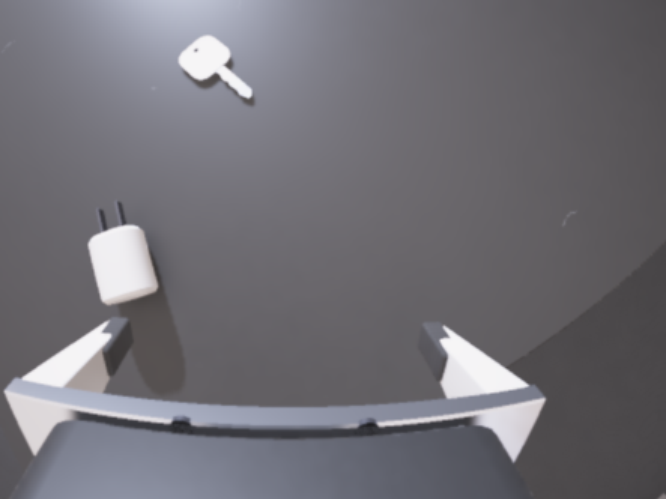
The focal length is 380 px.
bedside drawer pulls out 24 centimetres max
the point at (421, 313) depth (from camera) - 20.6 centimetres
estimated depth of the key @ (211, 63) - 20.5 centimetres
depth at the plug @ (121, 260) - 17.2 centimetres
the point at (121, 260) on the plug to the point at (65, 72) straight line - 15.8 centimetres
